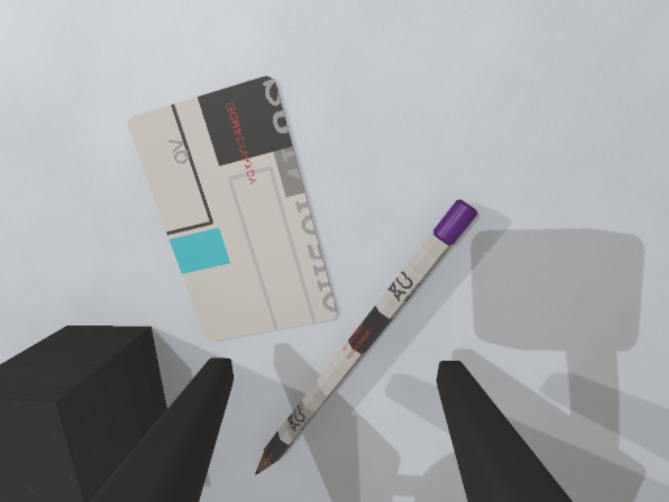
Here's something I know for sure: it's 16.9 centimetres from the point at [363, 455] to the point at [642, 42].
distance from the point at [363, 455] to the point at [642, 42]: 16.9 centimetres
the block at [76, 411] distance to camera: 11.5 centimetres
